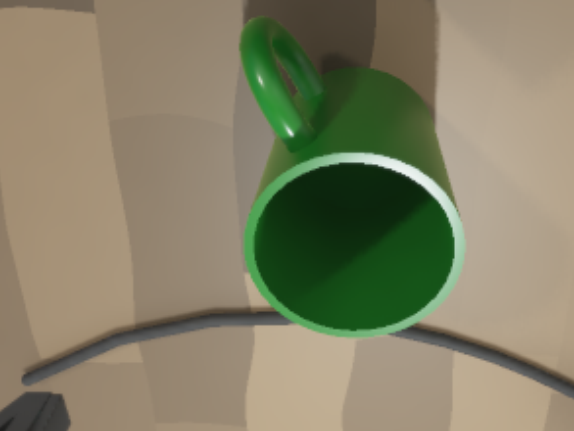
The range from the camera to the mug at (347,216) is 25.1 cm.
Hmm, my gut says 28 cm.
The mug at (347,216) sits 25.1 cm from the camera.
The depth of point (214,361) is 31.8 cm.
